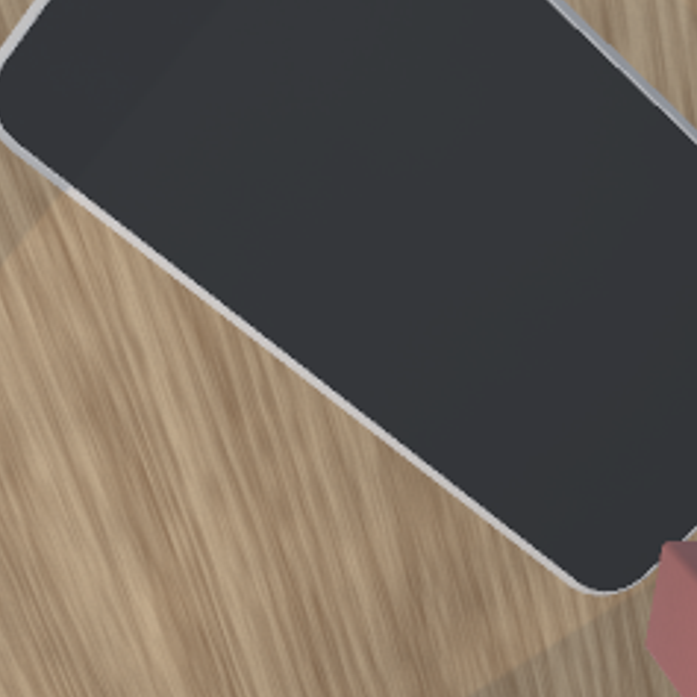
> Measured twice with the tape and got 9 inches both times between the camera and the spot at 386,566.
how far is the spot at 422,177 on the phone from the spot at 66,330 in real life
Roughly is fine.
3 inches
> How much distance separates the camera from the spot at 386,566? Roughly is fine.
9 inches
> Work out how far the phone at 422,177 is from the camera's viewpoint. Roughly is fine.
8 inches
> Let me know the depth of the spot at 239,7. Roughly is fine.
7 inches
